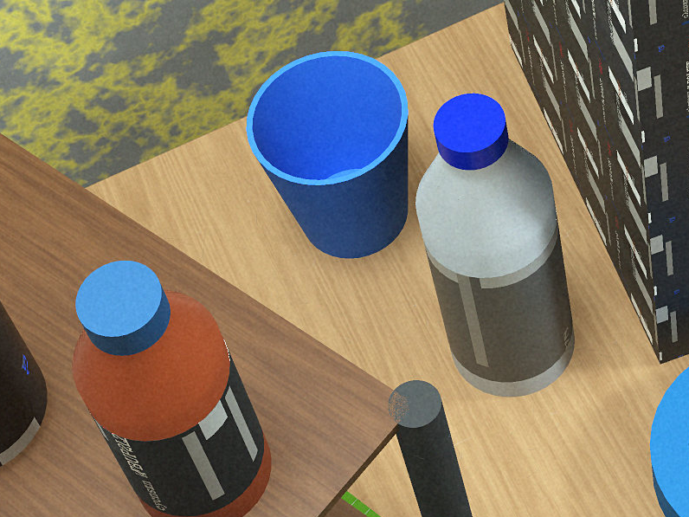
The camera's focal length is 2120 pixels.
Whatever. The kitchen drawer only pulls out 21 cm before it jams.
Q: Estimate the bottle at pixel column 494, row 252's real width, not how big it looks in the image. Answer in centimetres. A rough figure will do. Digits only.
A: 6
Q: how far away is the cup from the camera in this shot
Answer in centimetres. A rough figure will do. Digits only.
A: 108
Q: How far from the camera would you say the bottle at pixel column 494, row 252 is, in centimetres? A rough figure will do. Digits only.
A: 91
